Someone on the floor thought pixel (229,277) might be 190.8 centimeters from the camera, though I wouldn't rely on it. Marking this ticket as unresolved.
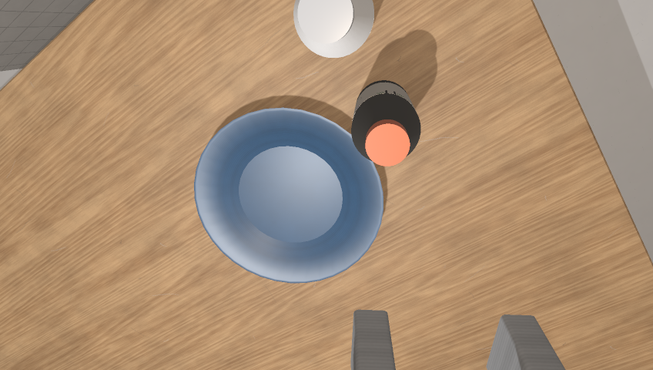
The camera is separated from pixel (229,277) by 48.1 centimeters.
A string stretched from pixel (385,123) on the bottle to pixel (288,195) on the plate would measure 19 centimeters.
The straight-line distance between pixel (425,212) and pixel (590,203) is 16.3 centimeters.
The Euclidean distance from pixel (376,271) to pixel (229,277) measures 18.1 centimeters.
